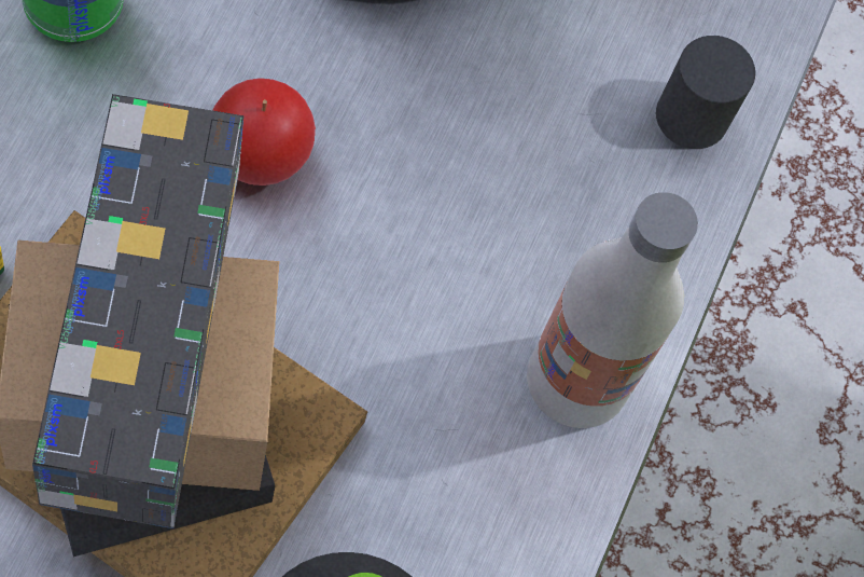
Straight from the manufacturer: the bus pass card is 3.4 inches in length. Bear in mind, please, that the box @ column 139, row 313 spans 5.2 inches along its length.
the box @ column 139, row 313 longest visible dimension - 5.2 inches
